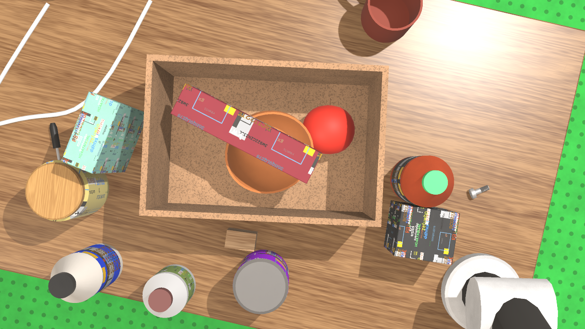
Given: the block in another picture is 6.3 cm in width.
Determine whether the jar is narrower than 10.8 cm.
Yes.
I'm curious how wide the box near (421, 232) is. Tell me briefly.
Somewhere near 6.8 cm.
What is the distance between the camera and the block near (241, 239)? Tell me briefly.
Approximately 106.2 cm.
